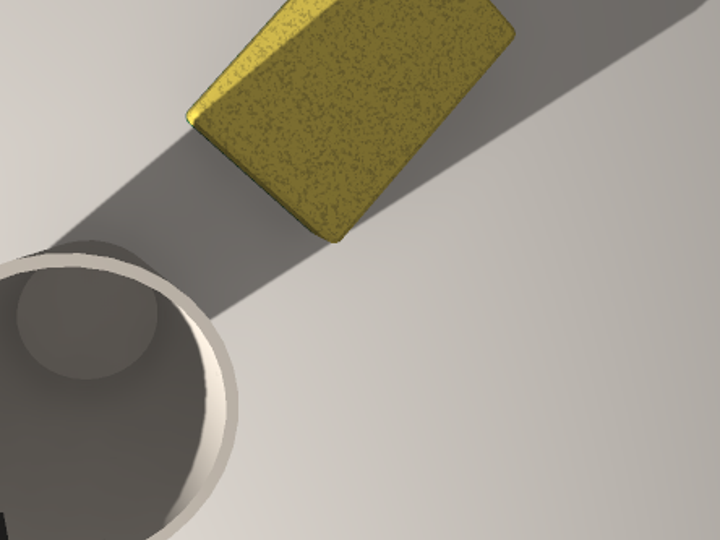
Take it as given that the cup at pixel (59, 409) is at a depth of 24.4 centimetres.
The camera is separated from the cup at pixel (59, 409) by 24.4 centimetres.
